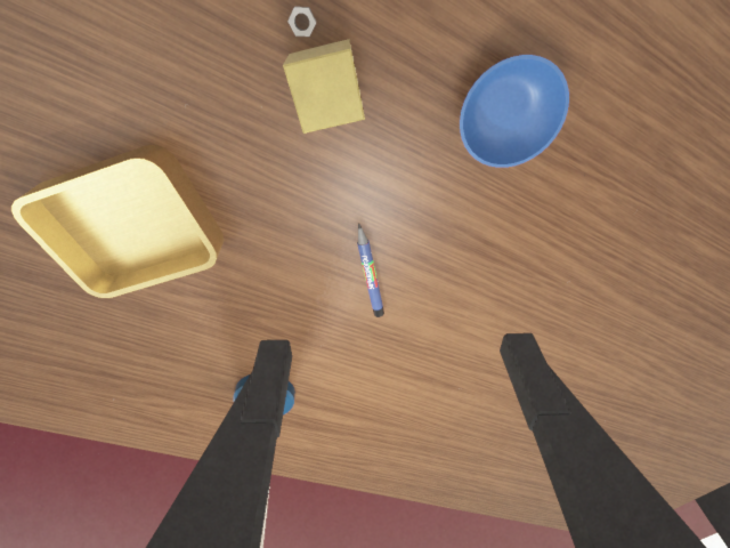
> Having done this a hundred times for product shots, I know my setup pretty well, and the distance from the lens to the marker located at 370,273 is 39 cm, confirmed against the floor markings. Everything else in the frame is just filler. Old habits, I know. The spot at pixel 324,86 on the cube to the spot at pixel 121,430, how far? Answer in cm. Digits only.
53.6
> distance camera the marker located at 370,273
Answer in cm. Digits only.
39
